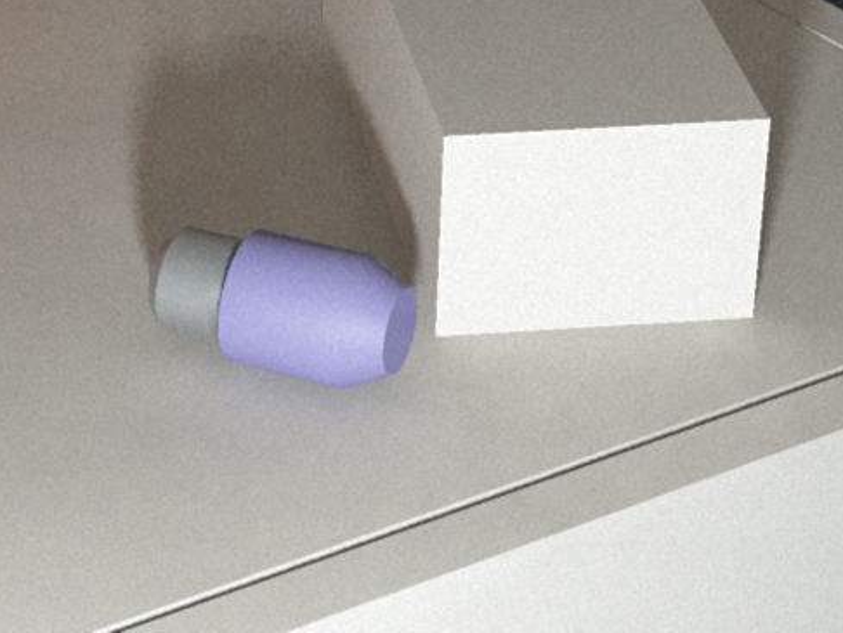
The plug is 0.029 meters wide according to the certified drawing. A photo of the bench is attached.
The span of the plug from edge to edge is 0.029 meters.
